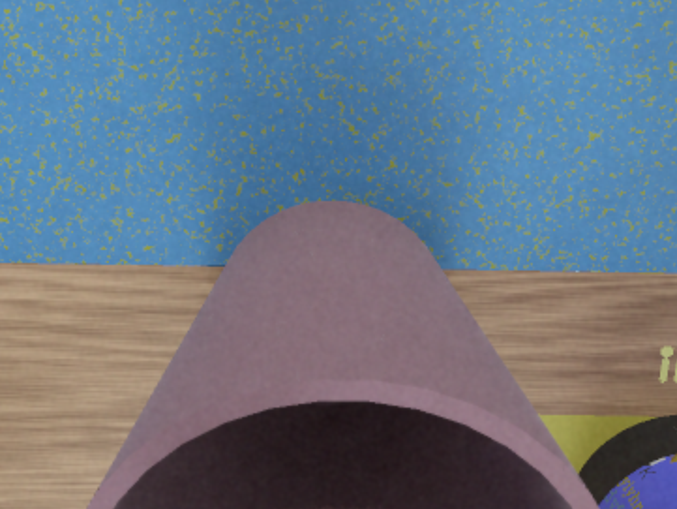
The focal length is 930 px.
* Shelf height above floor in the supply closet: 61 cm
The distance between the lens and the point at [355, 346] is 12.6 cm.
